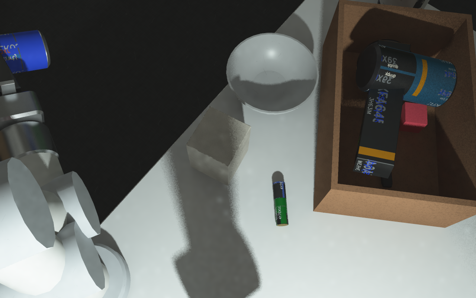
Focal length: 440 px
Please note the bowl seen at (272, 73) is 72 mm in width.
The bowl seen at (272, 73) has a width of 72 mm.
